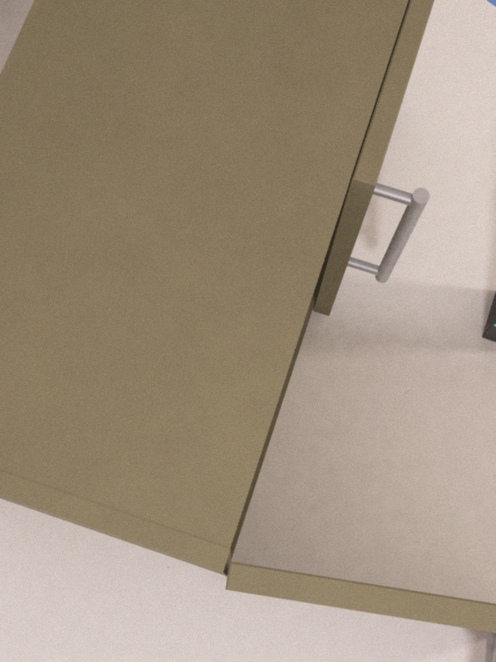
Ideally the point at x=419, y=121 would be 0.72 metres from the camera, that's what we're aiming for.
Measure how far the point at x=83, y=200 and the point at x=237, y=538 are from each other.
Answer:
0.318 metres
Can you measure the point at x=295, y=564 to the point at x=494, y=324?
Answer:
0.249 metres
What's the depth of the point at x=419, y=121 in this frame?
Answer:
0.816 metres
